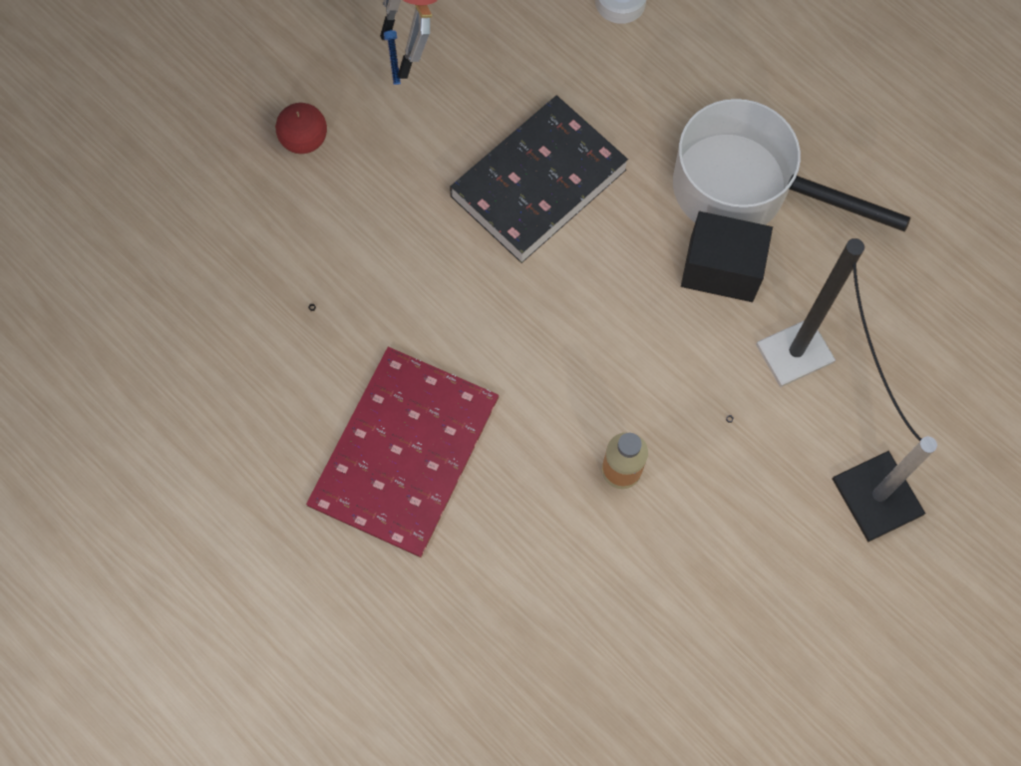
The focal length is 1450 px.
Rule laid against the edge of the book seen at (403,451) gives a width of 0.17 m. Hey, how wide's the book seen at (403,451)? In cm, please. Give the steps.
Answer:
Real size ~ 17.0 cm (as stated)
Answer: 17.0 cm
